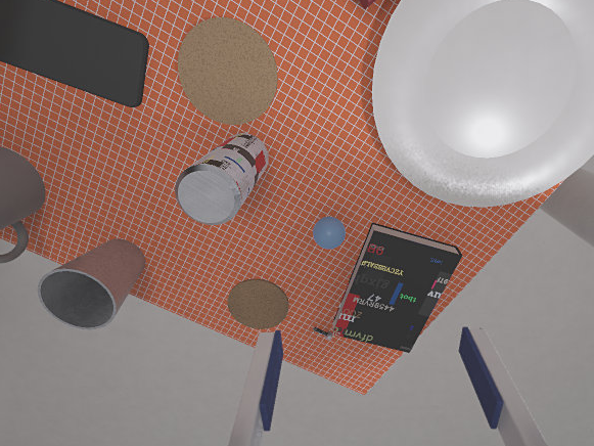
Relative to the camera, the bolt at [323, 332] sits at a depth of 0.496 m.
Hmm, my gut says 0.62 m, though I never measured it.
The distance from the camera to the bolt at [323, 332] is 0.496 m.
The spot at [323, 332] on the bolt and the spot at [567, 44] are 0.451 m apart.
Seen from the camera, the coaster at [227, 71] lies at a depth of 0.358 m.
